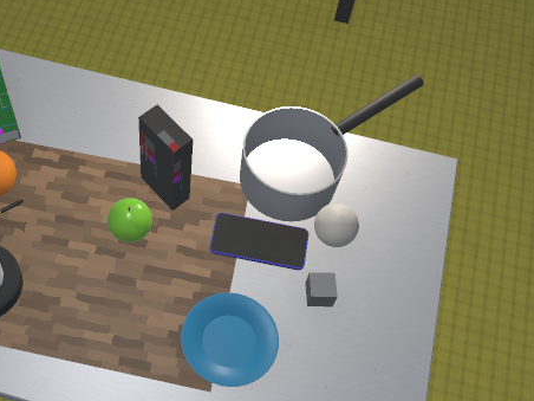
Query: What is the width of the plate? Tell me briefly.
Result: The width across the plate works out to 0.15 metres.
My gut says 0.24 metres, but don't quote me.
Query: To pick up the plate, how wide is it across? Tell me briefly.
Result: For the plate, the width is 0.15 metres.
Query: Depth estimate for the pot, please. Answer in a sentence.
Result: In camera coordinates, the pot has a depth of 1.43 metres.
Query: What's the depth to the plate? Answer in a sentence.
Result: Along the camera's viewing axis, the plate is 1.26 metres out.
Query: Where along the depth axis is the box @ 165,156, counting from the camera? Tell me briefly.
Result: The box @ 165,156 sits 1.25 metres from the camera.
